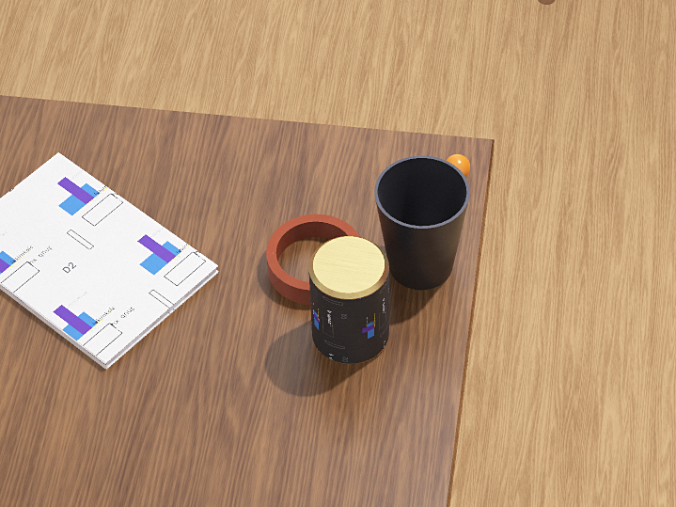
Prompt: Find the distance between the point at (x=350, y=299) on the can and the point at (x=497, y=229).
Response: 3.6 feet.

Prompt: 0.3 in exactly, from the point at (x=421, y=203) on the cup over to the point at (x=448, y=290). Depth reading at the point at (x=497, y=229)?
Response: 9.8 feet.

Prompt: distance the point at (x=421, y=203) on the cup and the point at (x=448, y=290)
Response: Roughly 0.3 feet. The 0.3 in figure must have the wrong number or unit.

